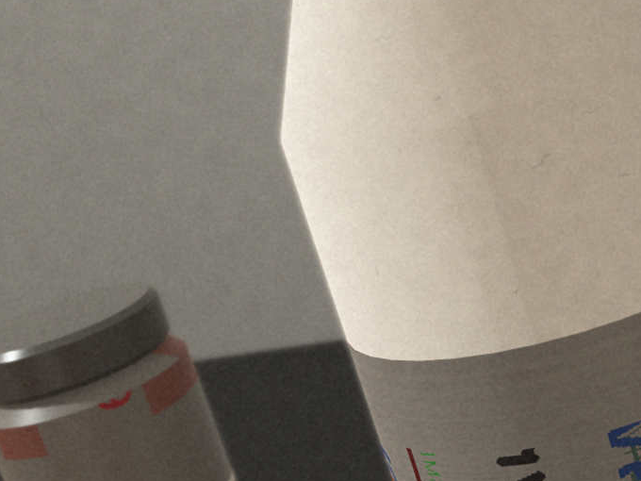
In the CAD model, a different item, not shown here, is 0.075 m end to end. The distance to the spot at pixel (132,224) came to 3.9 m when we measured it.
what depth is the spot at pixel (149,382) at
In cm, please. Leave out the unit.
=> 49.8
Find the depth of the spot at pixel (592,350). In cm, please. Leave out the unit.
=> 26.4
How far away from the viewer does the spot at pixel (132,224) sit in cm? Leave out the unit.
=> 390
